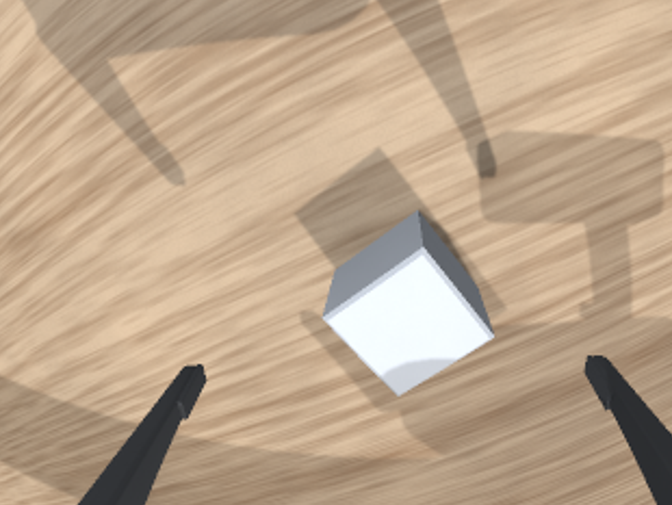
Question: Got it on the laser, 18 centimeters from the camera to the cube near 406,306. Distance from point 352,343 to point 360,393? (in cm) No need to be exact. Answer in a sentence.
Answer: I get 8 centimeters.

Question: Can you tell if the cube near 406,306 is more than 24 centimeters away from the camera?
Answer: No

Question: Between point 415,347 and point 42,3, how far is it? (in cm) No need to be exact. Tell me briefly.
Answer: 24 centimeters

